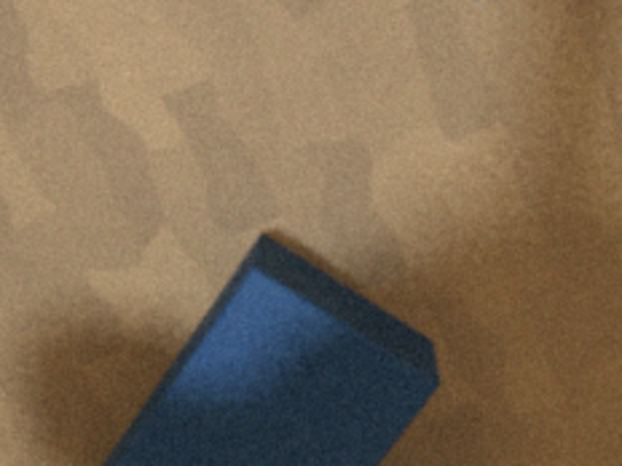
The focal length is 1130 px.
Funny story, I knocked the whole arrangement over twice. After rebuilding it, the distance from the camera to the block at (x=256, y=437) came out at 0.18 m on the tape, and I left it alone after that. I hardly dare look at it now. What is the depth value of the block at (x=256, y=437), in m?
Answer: 0.18 m.
